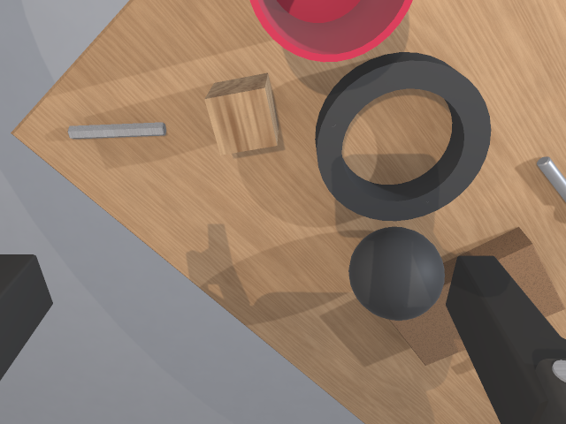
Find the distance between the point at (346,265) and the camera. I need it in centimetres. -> 35.2 cm
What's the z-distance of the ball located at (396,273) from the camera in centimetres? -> 28 cm
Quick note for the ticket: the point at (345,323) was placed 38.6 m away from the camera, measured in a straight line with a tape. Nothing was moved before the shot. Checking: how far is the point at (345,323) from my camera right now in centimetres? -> That 38.6 m doesn't fit this picture. I'd estimate 38.6 cm.
